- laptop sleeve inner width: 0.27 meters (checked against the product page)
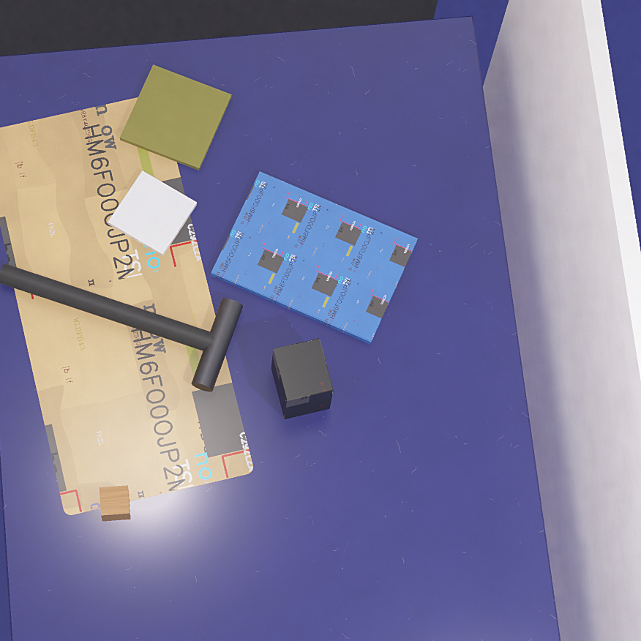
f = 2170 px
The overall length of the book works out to 0.21 meters.
